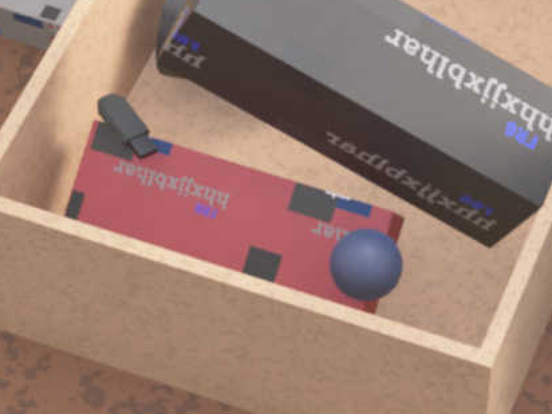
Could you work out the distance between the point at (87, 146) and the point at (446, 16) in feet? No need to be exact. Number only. 1
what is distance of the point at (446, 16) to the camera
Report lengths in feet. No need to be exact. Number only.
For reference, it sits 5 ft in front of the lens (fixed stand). 5
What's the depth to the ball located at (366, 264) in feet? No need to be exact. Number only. 4
